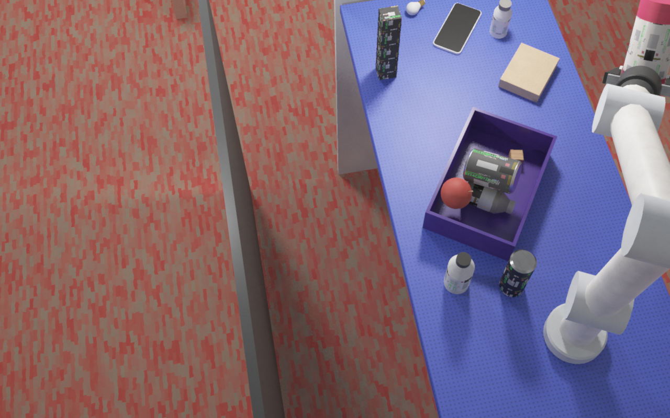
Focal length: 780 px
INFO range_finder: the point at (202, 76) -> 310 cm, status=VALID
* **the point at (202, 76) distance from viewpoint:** 310 cm
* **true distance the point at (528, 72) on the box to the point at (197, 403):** 143.4 cm
